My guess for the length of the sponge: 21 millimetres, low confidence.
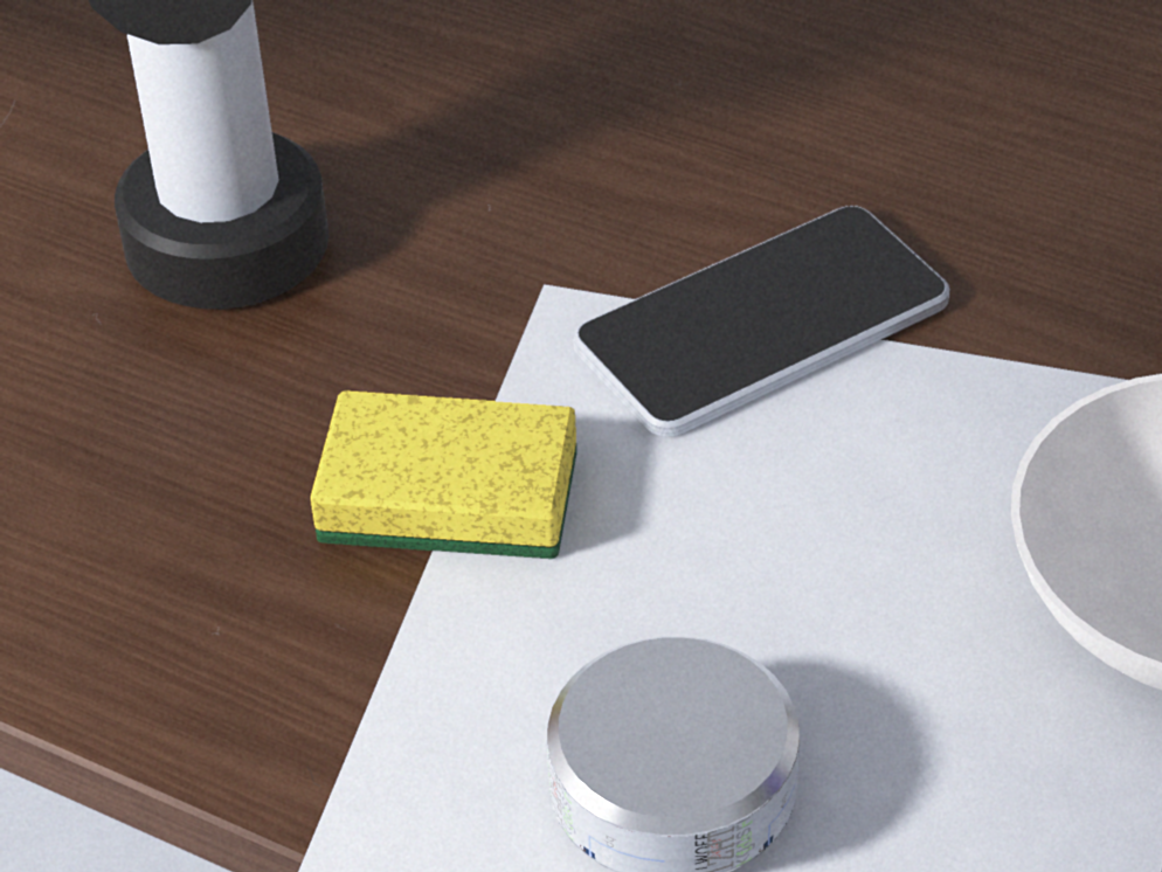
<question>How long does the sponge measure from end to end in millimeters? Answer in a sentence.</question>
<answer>The overall length of the sponge works out to 94 millimetres.</answer>
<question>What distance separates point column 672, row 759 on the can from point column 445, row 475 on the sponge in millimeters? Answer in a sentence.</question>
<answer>The segment joining point column 672, row 759 on the can and point column 445, row 475 on the sponge has a length of 165 millimetres.</answer>
